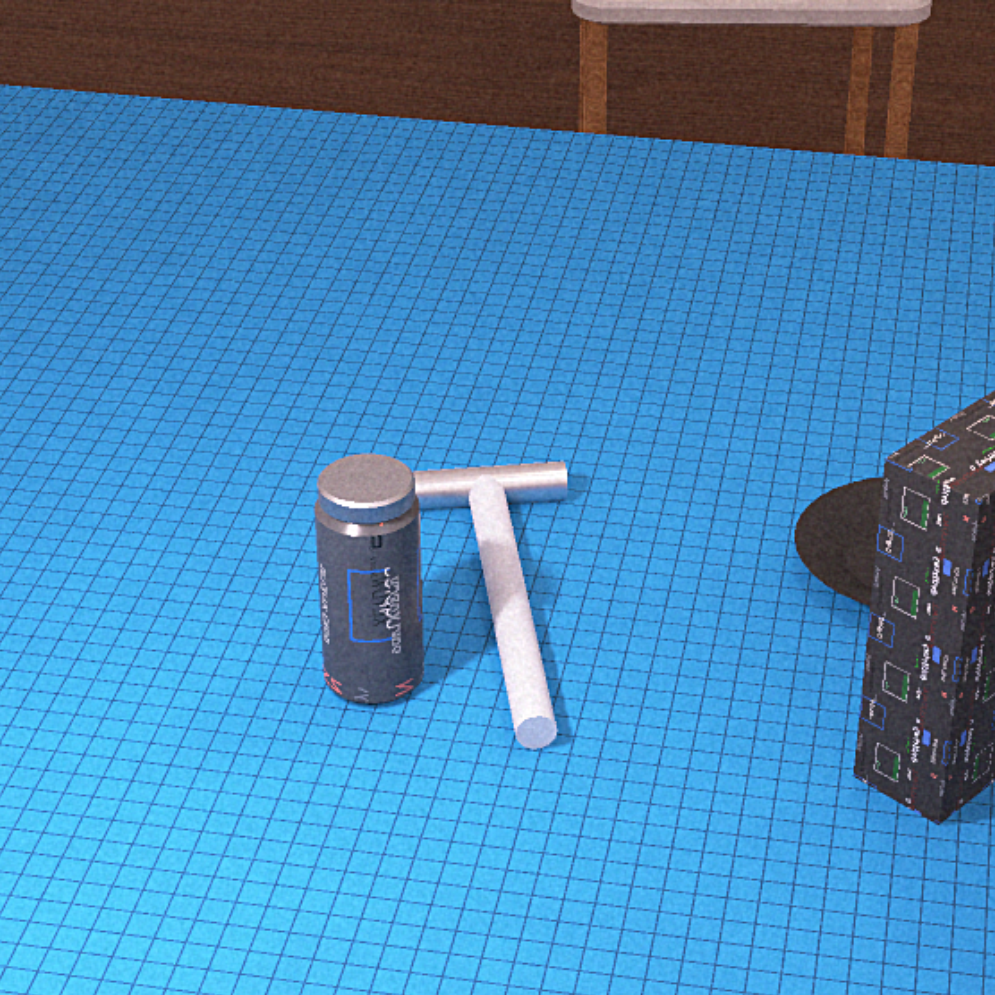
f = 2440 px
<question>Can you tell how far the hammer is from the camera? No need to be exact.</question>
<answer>155cm</answer>
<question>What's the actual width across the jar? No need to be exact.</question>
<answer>6cm</answer>
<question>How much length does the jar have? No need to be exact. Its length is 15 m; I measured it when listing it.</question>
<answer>That 15 m doesn't fit this picture. I'd estimate 15cm.</answer>
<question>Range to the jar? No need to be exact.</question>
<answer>142cm</answer>
